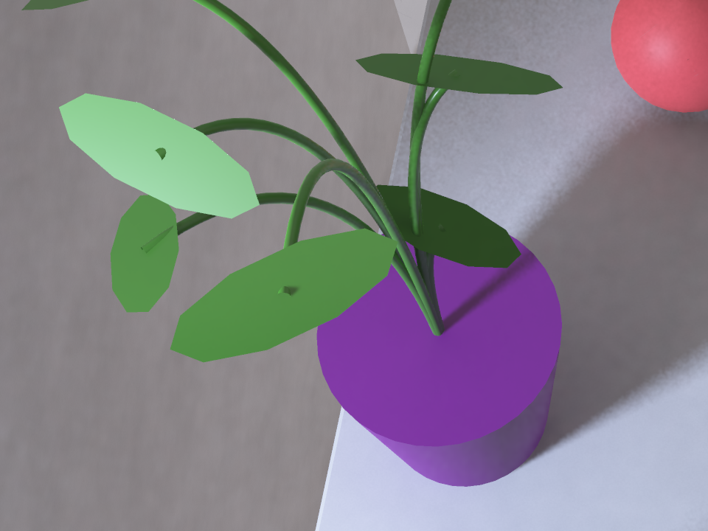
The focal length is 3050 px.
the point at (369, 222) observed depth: 223 cm
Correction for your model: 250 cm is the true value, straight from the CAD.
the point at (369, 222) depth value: 250 cm
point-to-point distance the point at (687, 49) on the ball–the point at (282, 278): 47 cm
